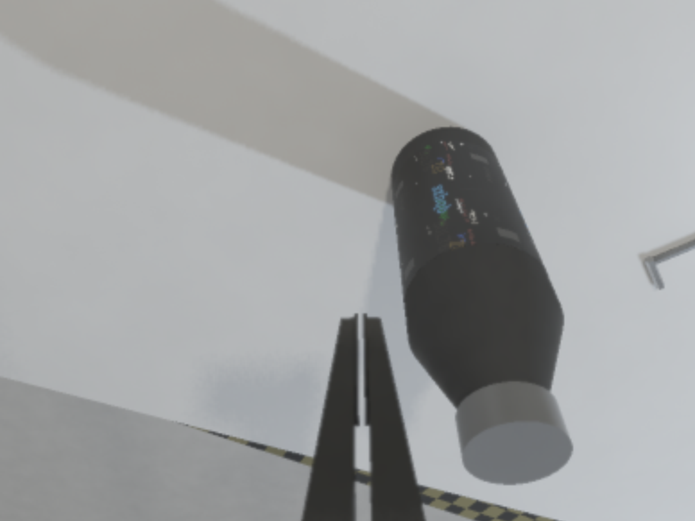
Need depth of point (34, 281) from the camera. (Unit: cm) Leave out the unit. 32.4
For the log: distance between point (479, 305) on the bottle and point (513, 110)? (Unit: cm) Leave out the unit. 12.3
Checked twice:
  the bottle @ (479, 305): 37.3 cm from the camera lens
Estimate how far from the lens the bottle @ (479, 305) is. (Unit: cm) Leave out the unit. 37.3
